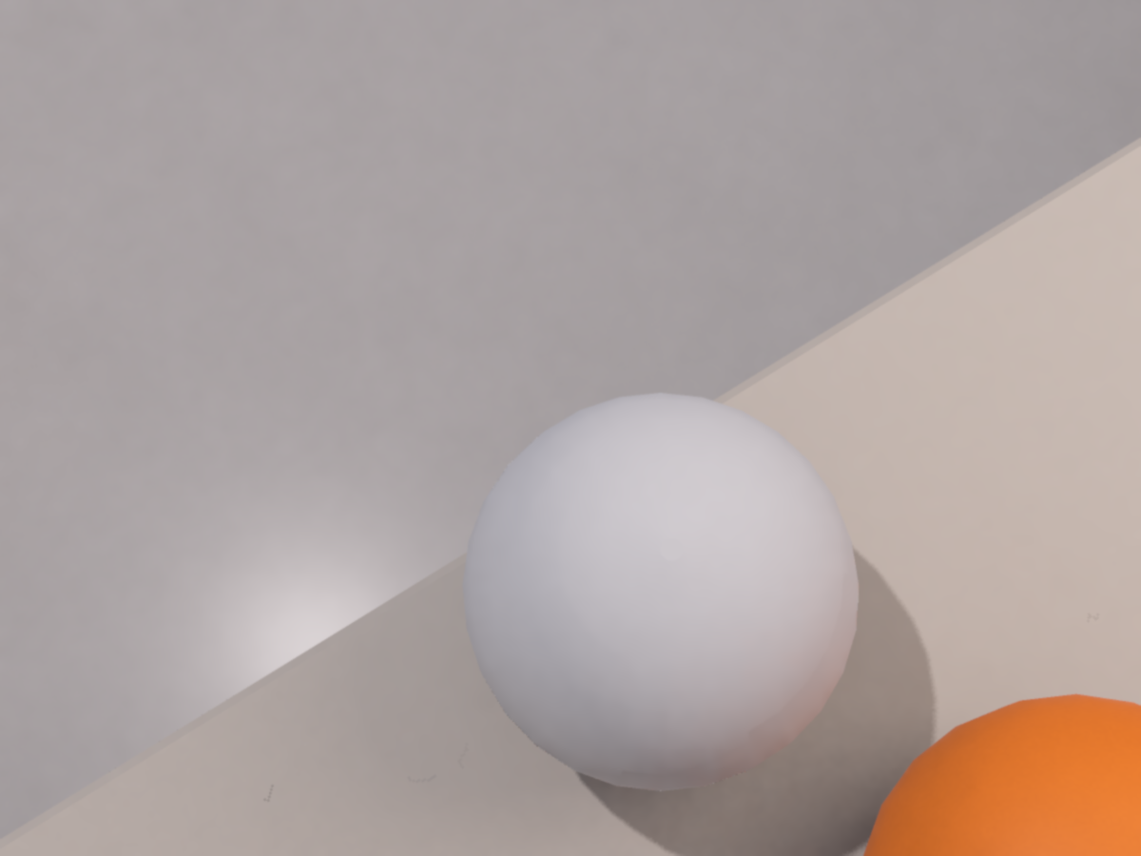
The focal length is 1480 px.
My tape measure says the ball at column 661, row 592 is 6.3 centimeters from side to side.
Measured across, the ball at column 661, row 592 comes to 6.3 centimeters.
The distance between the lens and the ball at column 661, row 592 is 21.7 centimeters.
